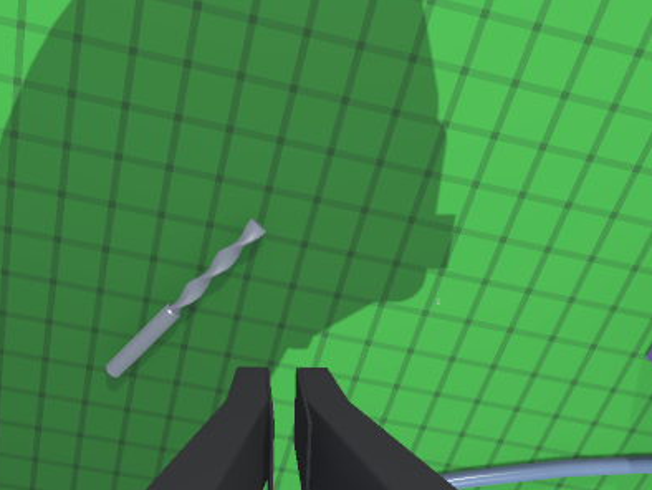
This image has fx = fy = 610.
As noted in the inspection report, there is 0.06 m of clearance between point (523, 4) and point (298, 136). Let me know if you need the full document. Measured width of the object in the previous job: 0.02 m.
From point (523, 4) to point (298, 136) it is 0.06 m.
